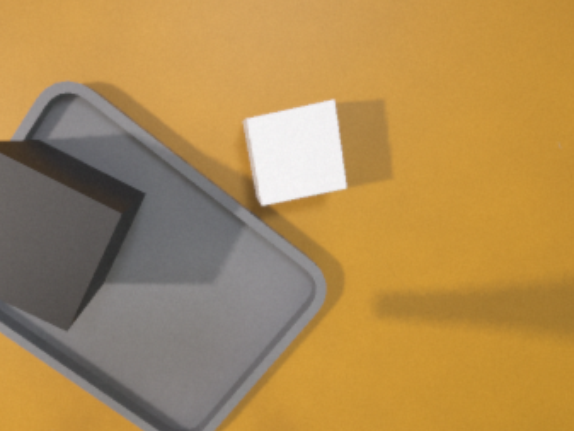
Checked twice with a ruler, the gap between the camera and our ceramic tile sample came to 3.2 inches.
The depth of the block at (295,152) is 7 inches.
